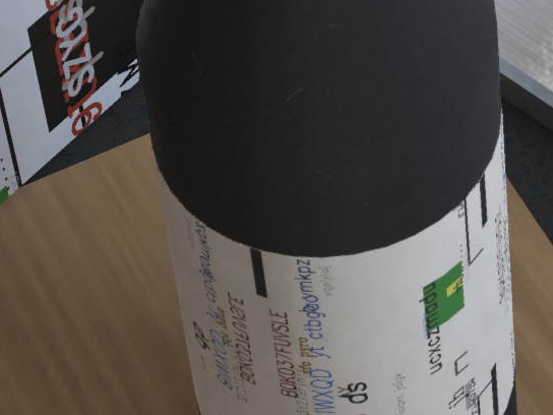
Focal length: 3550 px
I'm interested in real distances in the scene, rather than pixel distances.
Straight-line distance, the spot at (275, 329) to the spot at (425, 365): 1.2 in.
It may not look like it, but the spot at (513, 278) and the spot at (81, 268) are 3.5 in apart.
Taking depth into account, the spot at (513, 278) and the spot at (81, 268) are 3.5 in apart.
